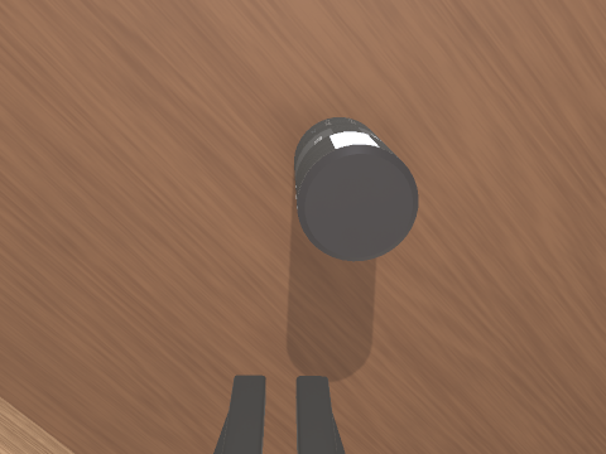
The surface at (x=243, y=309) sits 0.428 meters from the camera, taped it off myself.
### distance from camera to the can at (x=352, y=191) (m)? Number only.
0.274

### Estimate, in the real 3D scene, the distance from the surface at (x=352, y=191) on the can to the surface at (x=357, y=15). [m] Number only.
0.151

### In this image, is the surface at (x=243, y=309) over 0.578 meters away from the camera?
no

